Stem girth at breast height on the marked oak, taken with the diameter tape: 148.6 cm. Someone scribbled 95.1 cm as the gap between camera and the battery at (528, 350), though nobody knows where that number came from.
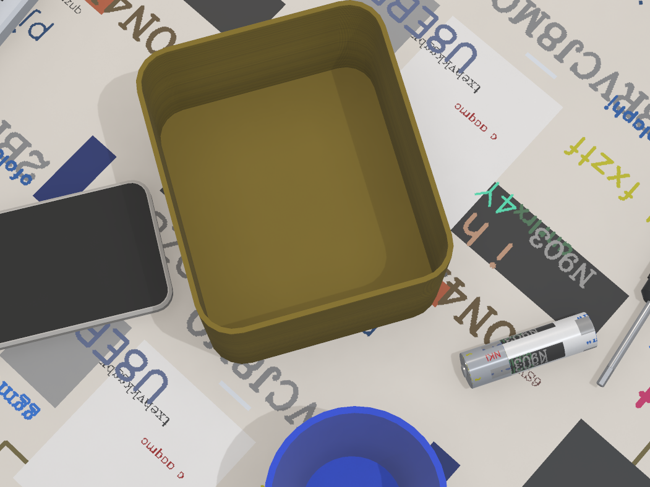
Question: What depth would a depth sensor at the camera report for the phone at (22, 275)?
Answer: 69.9 cm

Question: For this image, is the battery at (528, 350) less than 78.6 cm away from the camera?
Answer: Yes

